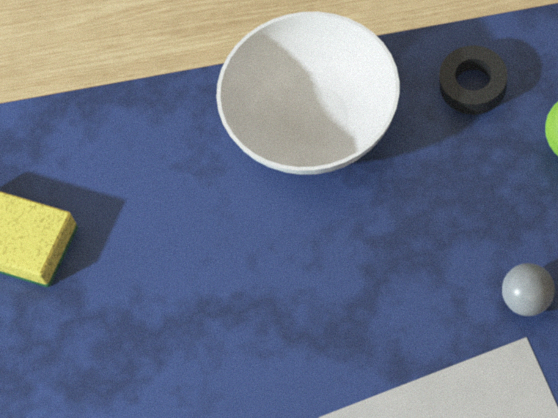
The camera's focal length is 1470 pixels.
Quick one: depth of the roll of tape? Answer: 51.2 inches.
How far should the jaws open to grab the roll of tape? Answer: 2.3 inches.
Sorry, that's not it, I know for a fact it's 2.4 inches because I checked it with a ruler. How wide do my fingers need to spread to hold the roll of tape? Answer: 2.4 inches.
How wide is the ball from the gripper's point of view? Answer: 1.7 inches.
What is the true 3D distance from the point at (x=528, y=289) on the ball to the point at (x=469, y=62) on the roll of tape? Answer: 9.5 inches.
